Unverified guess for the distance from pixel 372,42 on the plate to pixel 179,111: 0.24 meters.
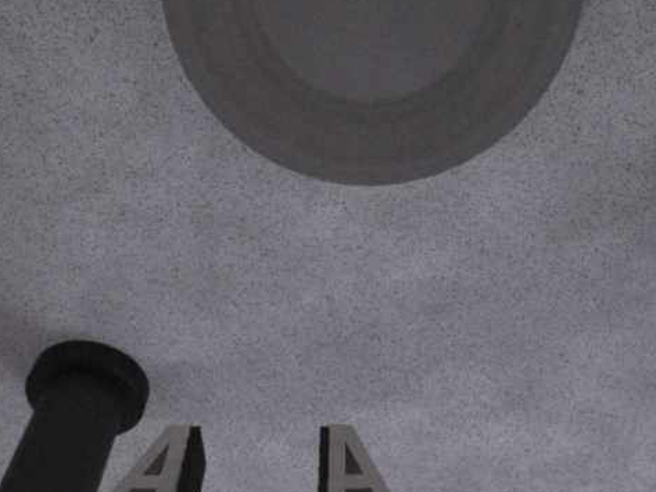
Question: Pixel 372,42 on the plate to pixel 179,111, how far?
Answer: around 0.122 meters

